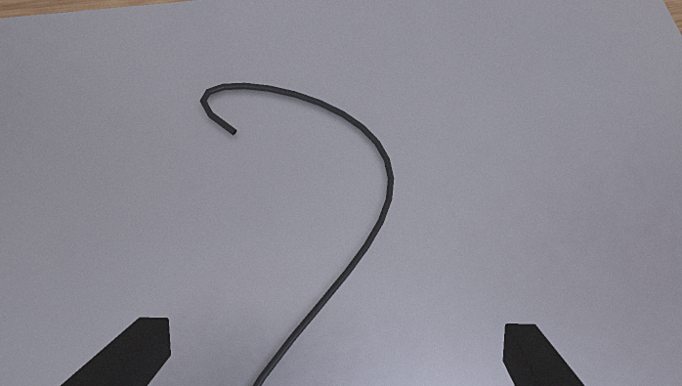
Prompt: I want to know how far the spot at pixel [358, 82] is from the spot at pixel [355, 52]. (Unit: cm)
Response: 2.2 cm

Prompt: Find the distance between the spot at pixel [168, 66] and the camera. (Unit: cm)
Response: 28.6 cm

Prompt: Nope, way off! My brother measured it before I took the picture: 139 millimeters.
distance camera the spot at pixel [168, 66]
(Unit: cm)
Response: 13.9 cm

